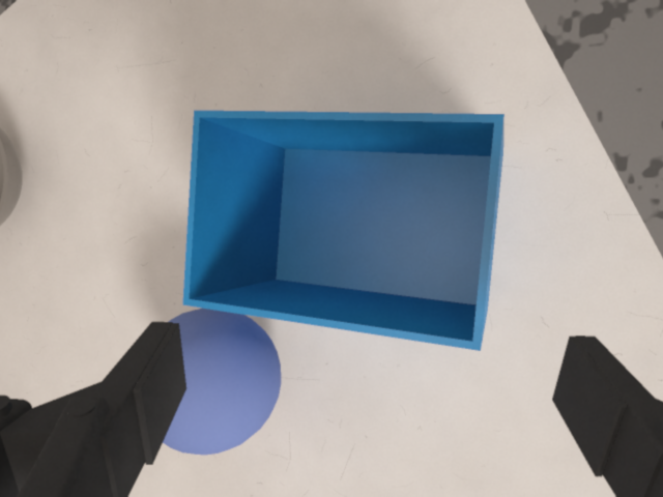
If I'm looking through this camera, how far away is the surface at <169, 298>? Close to 27.7 cm.
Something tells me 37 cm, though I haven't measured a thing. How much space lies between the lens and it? That's 27.7 cm.
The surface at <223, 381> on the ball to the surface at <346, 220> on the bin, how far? Roughly 9.3 cm.
